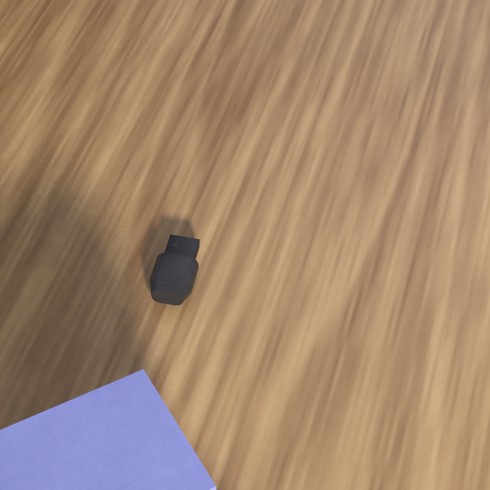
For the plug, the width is 0.017 m.
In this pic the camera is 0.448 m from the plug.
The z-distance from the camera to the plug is 0.448 m.
